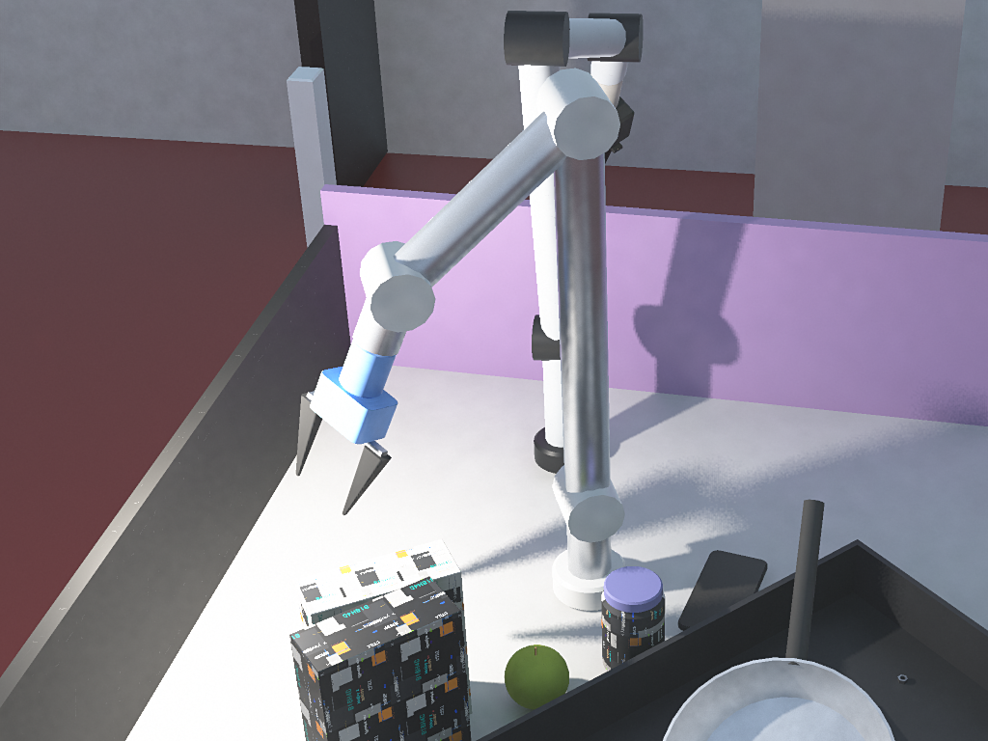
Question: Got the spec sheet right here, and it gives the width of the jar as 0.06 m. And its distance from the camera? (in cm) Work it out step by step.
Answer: Physical size ≈ 6.0 cm (your figure)
Opposite edges: (602, 618), (664, 618)
Apparent size = 664 - 602 = 62 px
Focal length ≈ 1650 px
Depth = focal length · physical size / apparent size = 1650 · 6.0 / 62 = 159.7 cm
